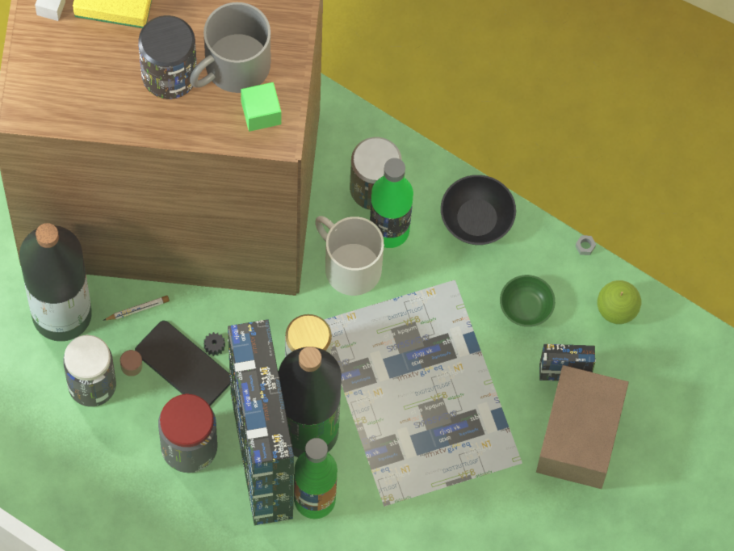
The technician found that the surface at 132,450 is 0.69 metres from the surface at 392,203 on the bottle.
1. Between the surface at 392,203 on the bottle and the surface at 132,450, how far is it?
0.69 metres
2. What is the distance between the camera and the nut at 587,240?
6.2 metres
